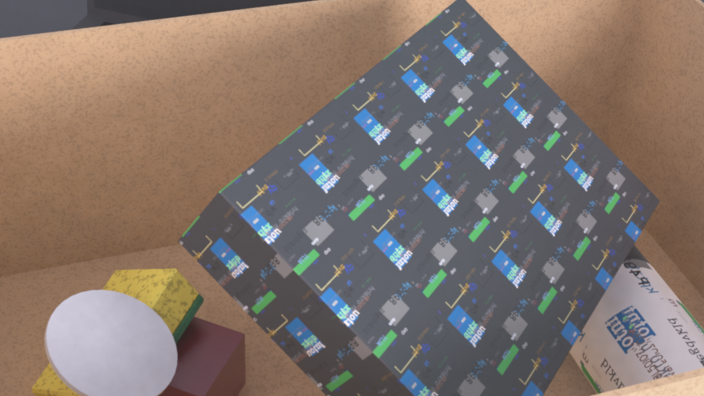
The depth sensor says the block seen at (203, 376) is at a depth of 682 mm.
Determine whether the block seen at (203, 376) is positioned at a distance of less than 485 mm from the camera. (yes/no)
no
